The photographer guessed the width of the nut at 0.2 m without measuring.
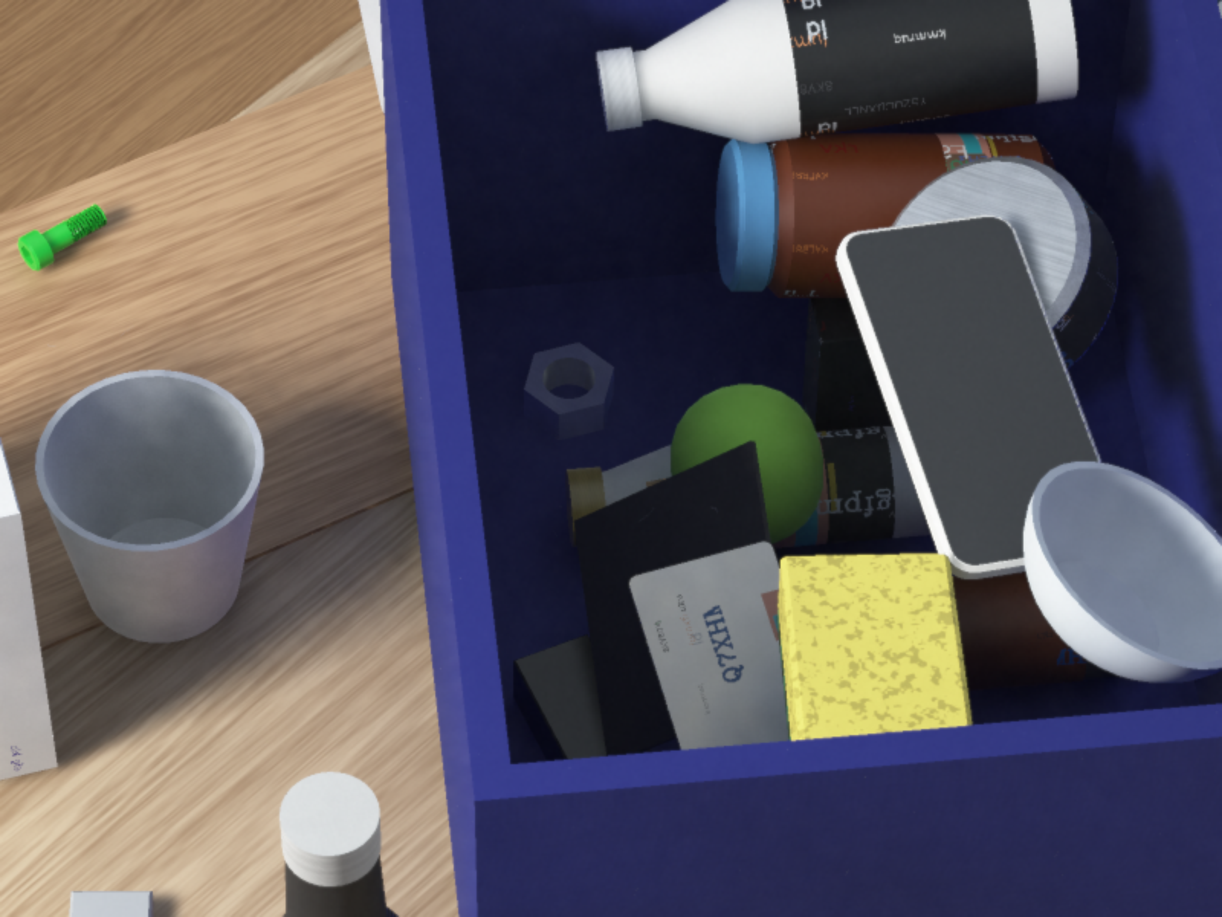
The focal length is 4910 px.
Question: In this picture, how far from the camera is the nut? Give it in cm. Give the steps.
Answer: Real size ~ 3.5 cm
Opposite edges: (524, 391), (613, 391)
Size in pixels = 613 - 524 = 89 px
Depth = focal length * real size / size in pixels = 4910 * 3.5 / 89 = 193.1 cm
